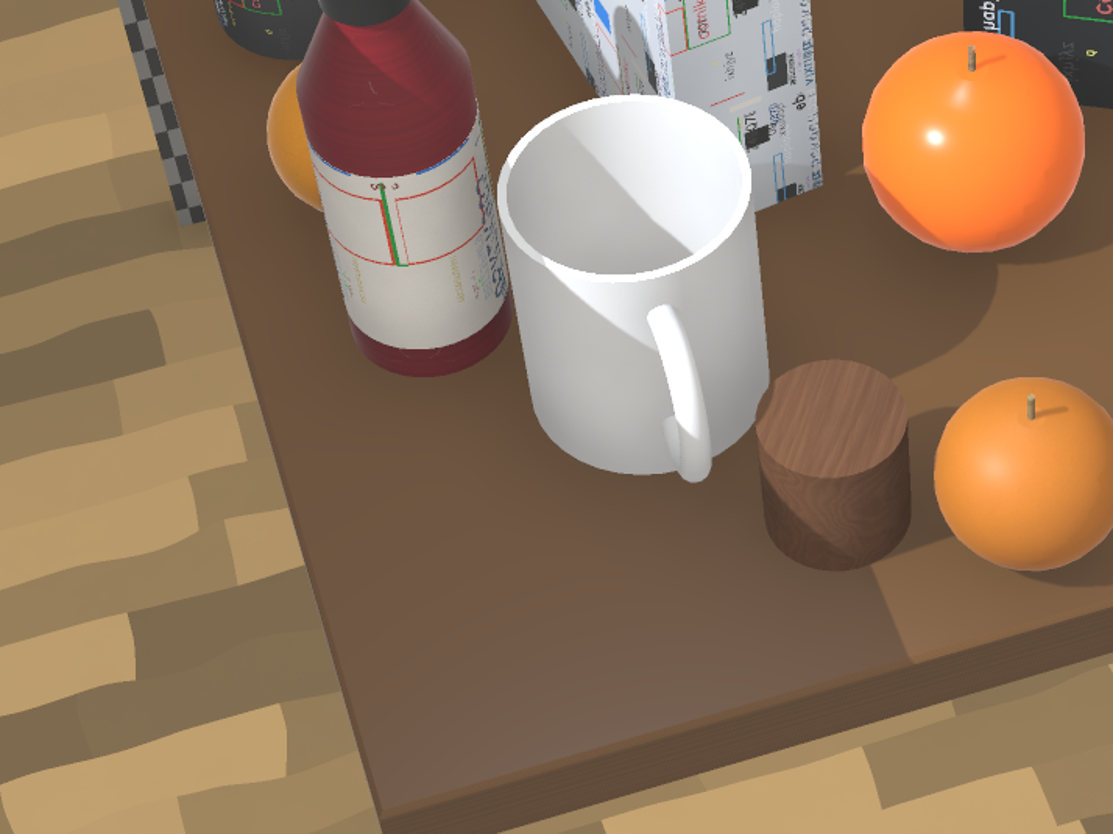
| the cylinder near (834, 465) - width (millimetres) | 47 |
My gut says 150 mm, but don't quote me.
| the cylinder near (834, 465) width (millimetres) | 47 |
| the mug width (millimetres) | 79 |
